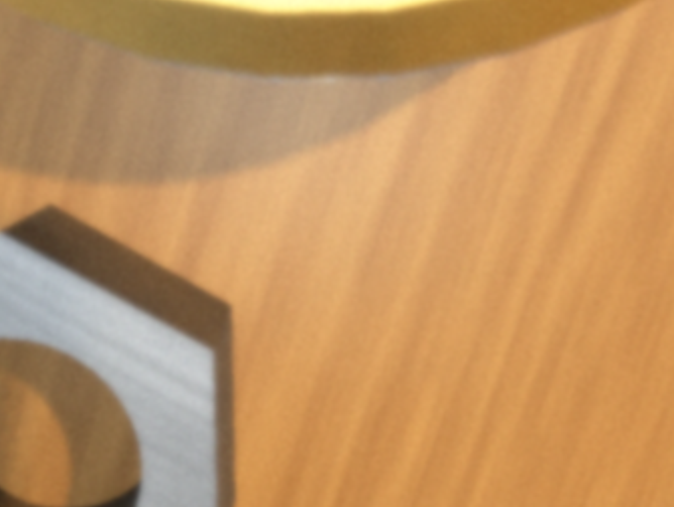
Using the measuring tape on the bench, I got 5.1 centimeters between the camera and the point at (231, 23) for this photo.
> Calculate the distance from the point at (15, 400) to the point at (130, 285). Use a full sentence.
Measured point to point, the point at (15, 400) and the point at (130, 285) are 1.6 centimeters apart.
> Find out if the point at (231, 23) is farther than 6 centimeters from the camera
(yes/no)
No
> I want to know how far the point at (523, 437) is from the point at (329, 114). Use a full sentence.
The vector from the point at (523, 437) to the point at (329, 114) has a length of 2.5 centimeters.
